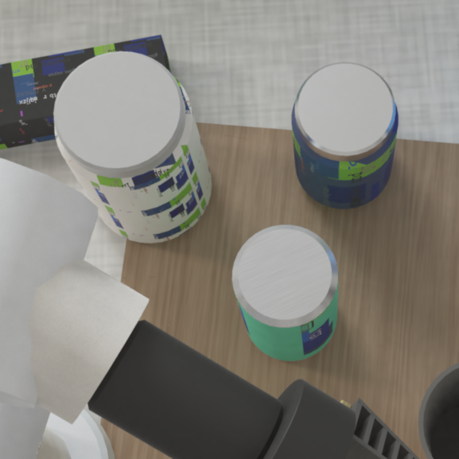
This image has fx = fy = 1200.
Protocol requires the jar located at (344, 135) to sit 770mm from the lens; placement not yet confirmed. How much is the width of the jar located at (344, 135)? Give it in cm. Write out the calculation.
Distance from the camera ~ 79.6 cm
Endpoints: (292, 135), (396, 135)
Size in pixels = 396 - 292 = 104 px
Actual size = distance from the camera * size in pixels / focal length = 79.6 * 104 / 1200 = 6.9 cm
